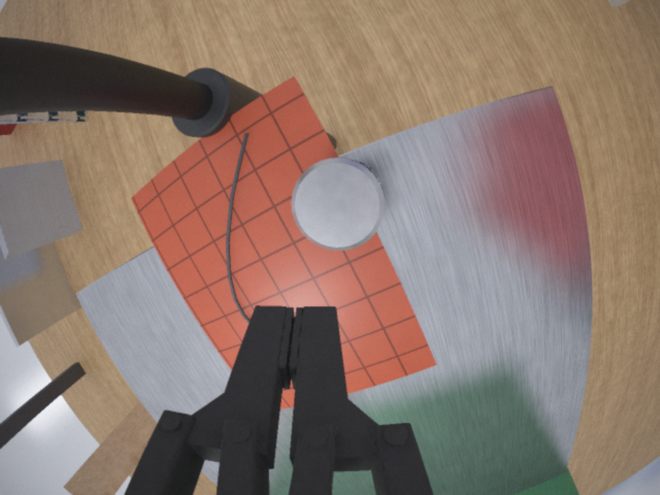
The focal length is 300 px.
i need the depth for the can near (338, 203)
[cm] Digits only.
22.5
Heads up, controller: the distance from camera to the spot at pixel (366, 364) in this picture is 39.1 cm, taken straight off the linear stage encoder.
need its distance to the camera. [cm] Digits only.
39.1
